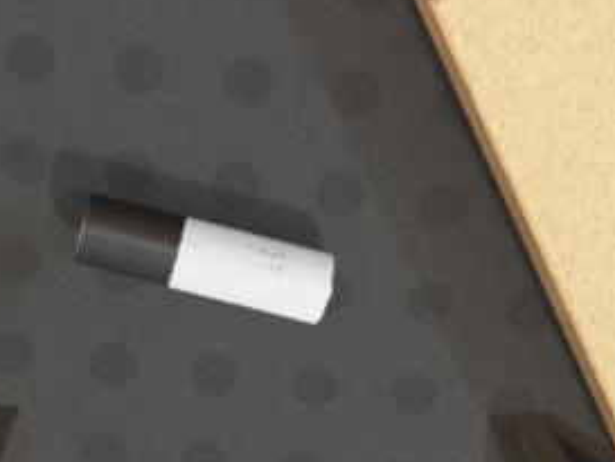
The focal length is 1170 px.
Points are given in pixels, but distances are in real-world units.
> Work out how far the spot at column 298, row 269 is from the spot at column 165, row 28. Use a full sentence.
In the real scene, the spot at column 298, row 269 and the spot at column 165, row 28 are separated by 5.4 centimeters, point to point.
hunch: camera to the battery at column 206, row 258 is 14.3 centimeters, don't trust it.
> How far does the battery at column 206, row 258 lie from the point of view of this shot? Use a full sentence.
The battery at column 206, row 258 sits 22.8 centimeters from the camera.
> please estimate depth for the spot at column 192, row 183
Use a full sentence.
Relative to the camera, the spot at column 192, row 183 sits at a depth of 23.6 centimeters.
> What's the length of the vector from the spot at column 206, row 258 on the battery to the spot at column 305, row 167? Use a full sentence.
The Euclidean distance from the spot at column 206, row 258 on the battery to the spot at column 305, row 167 measures 2.8 centimeters.
